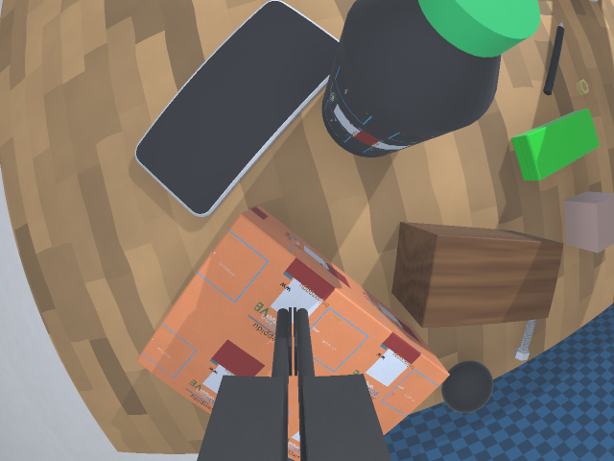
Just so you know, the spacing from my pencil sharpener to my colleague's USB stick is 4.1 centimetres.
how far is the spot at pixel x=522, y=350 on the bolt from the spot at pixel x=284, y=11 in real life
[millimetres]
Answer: 317
